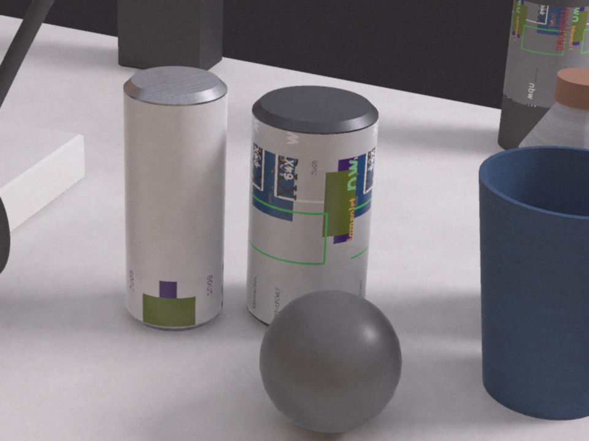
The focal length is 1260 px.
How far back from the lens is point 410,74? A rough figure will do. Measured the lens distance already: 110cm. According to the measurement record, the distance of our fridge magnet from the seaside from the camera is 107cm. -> The camera is 110cm from point 410,74.
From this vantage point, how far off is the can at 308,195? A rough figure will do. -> 50cm from the camera.
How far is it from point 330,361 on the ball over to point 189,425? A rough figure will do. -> I get 6cm.
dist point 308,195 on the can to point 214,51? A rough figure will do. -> I get 37cm.
